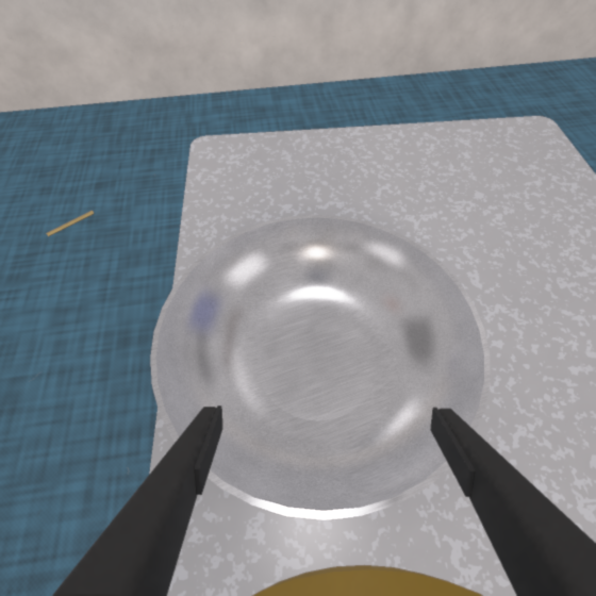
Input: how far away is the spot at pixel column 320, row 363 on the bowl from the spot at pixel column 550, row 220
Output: 23.5 cm.
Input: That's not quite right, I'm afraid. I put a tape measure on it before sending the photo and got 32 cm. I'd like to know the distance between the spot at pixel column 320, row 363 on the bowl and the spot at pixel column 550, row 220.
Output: 32 cm.
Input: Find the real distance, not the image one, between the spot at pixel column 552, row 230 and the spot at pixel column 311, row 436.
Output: 35.4 cm.
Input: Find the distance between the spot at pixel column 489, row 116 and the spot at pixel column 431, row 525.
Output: 54.6 cm.
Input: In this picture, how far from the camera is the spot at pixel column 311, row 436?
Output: 31.4 cm.
